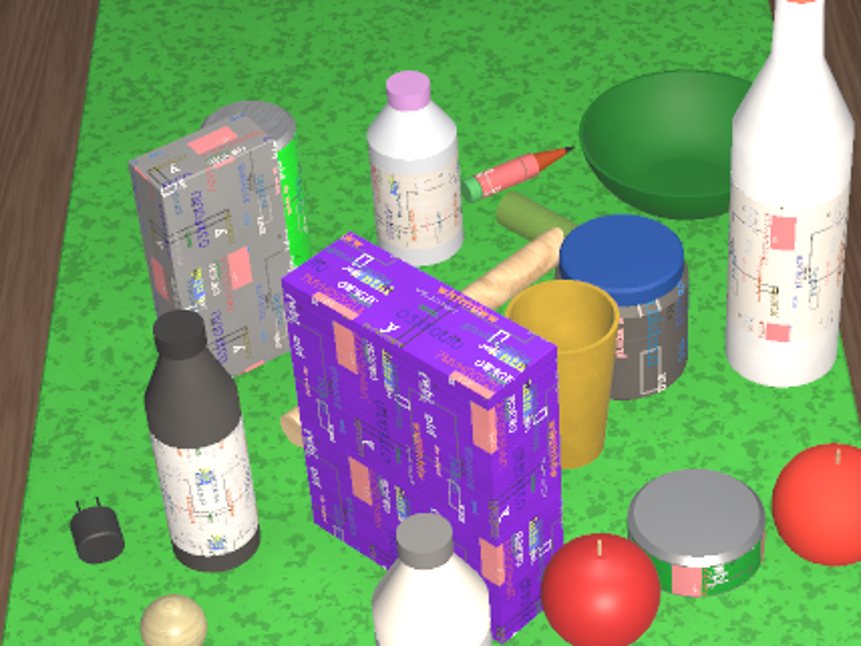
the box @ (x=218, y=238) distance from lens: 1.52 m
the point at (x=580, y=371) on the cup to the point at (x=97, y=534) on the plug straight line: 0.32 m
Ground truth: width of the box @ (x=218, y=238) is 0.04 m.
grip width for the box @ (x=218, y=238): 0.04 m
